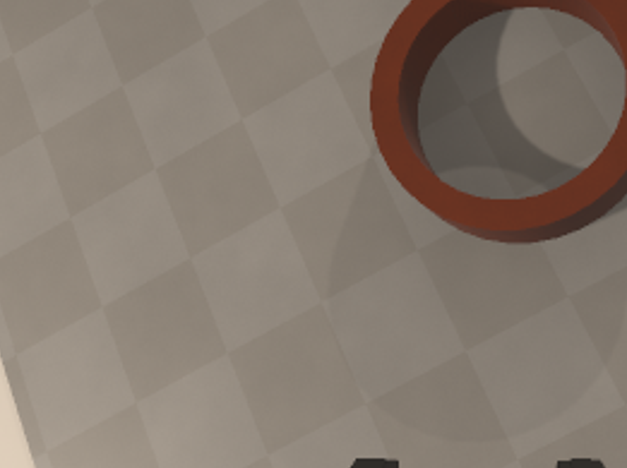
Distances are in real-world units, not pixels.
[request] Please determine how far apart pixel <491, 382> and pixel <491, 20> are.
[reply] ~12.8 centimeters
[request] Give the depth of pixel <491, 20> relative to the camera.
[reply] Its depth is about 34.7 centimeters.
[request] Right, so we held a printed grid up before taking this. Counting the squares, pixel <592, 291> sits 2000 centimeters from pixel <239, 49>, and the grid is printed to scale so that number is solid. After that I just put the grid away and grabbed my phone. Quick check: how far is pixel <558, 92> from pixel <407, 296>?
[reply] Around 8.8 centimeters.
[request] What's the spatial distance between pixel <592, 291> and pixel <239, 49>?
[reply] I think there's been a mix-up: it looks like 16.4 centimeters, not 2000 centimeters.
